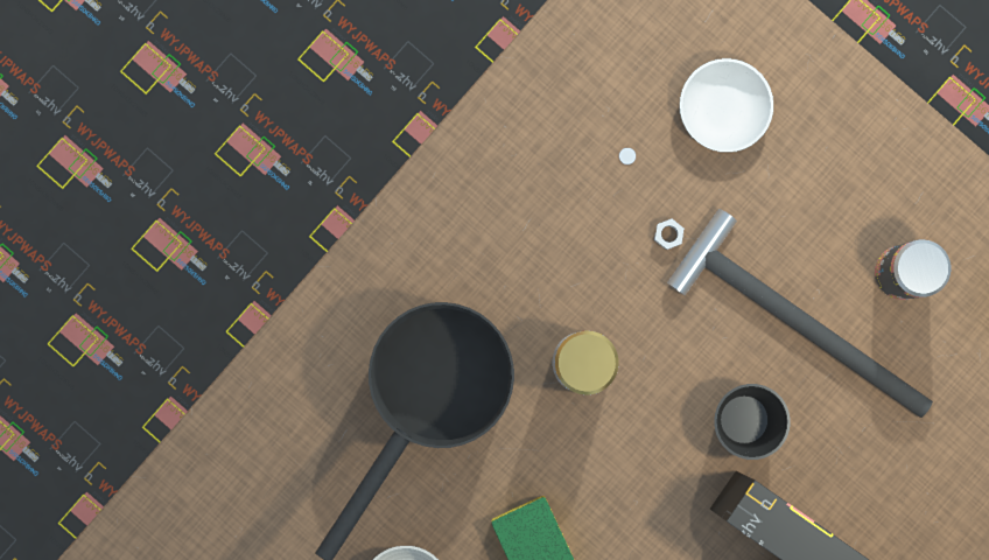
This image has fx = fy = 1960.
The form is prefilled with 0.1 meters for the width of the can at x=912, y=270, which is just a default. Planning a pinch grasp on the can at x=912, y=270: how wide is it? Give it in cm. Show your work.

Distance from the camera: about 225.8 cm
Endpoints: (908, 242), (916, 297)
Size in the image = sqrt((916 - 908)^2 + (297 - 242)^2) = 56 px
Actual size = distance from the camera * size in the image / focal length = 225.8 * 56 / 1960 = 6.5 cm
